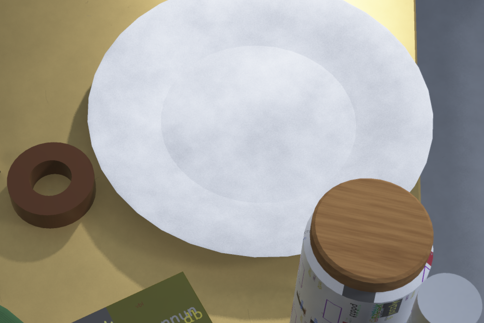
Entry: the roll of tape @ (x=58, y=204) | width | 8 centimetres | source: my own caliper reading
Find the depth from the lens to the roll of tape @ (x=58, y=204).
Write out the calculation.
Physical size ~ 8.0 cm (as stated)
Edge pixels: (10, 195), (93, 174)
Size in the image = sqrt((93 - 10)**2 + (195 - 174)**2) = 86 px
Focal length ~ 1050 px
Depth = focal length * physical size / size in the image = 1050 * 8.0 / 86 = 97.7 cm
